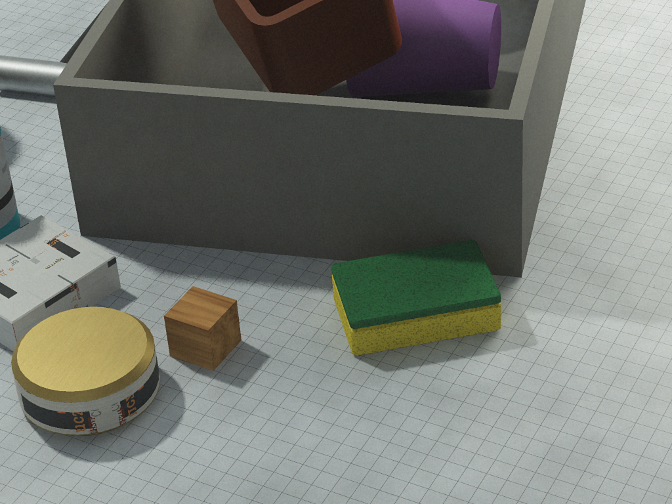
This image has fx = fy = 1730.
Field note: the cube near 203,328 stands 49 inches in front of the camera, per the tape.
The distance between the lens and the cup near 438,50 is 57.8 inches.
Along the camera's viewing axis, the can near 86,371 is 47.6 inches out.
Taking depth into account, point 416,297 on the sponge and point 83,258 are 10.4 inches apart.
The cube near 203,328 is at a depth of 49 inches.
